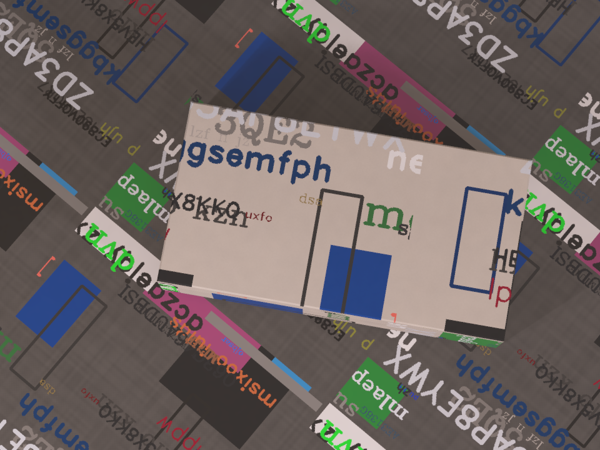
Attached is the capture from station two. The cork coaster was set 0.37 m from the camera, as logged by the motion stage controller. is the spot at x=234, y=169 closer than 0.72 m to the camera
No.
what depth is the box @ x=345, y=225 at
0.85 m.
